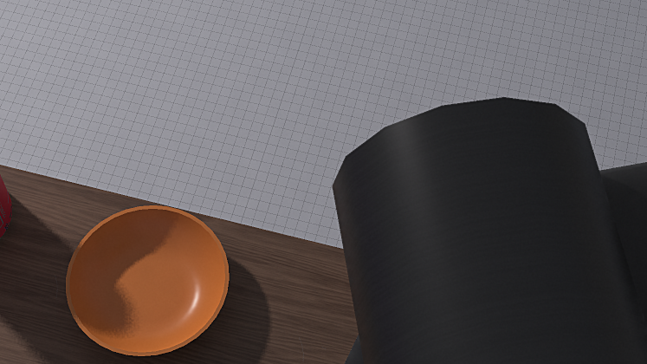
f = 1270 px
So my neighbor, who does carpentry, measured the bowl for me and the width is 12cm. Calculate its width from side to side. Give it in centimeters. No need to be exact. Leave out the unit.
12
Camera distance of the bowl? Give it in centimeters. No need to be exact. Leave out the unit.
97
